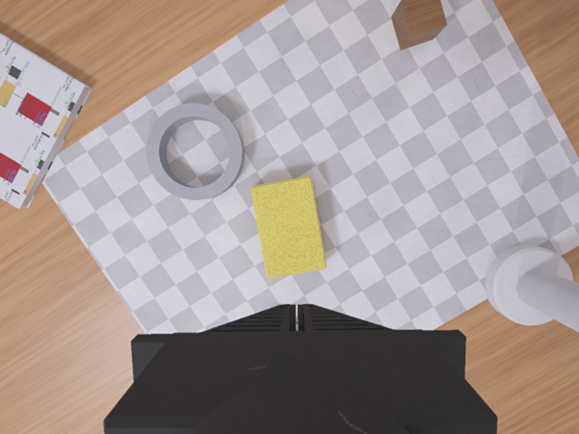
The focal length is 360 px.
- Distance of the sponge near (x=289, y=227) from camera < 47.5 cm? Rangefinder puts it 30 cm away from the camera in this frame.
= yep
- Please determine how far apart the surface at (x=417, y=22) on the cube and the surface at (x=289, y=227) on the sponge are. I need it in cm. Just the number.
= 19.1
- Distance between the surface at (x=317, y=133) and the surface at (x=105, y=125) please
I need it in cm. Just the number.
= 18.9
